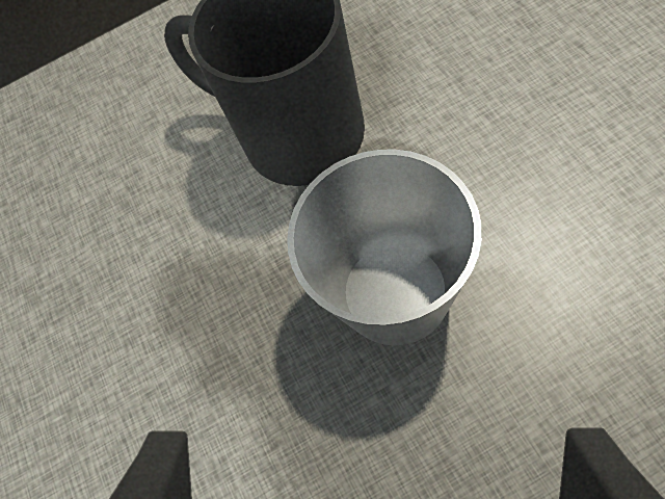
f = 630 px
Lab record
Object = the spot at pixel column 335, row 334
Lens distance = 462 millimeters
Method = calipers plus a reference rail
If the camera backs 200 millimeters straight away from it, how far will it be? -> 662 millimeters
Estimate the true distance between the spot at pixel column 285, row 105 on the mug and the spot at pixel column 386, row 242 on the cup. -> 127 millimeters
